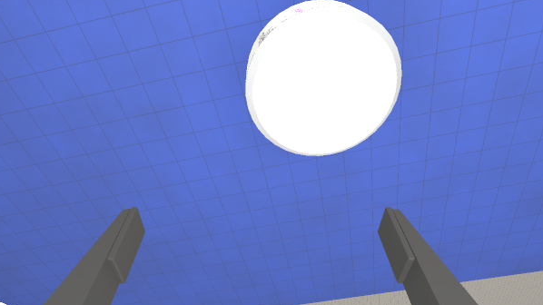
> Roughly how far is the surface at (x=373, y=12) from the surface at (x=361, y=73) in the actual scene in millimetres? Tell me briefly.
About 44 mm apart.
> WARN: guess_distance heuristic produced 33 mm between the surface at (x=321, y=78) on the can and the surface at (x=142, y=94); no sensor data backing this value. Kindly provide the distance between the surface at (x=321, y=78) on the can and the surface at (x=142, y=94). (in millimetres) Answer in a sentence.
They're about 117 mm apart.
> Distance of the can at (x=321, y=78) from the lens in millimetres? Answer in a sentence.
I'd say 159 mm.
